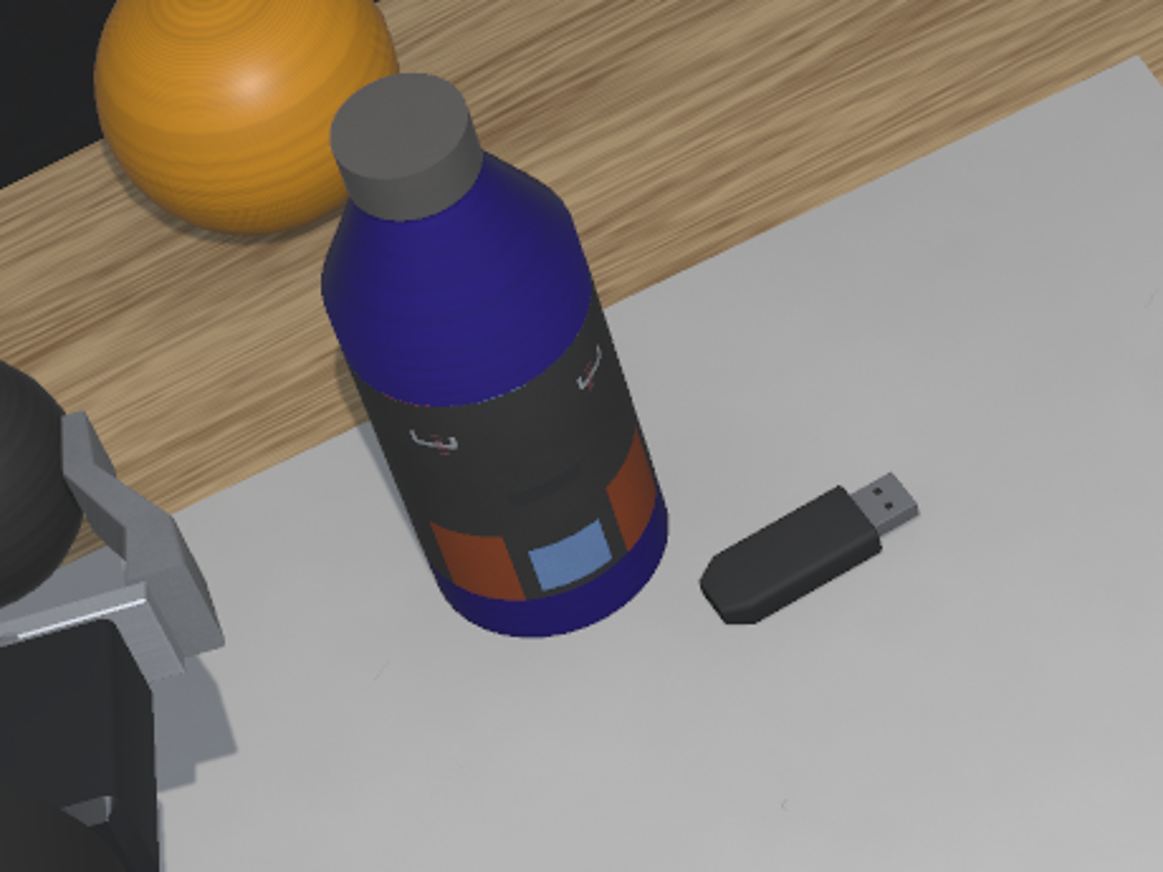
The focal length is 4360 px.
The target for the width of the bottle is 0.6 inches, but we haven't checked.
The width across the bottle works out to 2.2 inches.
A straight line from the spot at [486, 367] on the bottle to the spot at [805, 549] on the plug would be 4.1 inches long.
